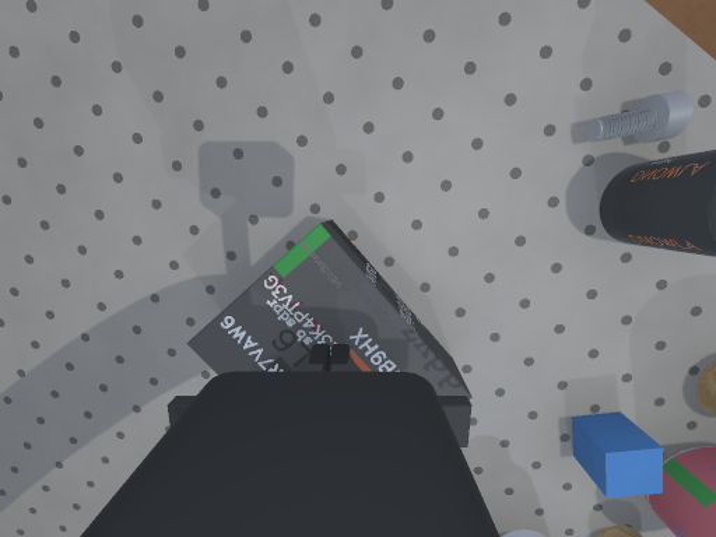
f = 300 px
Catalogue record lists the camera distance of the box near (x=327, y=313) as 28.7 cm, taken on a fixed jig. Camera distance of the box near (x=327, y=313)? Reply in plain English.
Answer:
The camera sees the box near (x=327, y=313) at a depth of 28.7 cm.
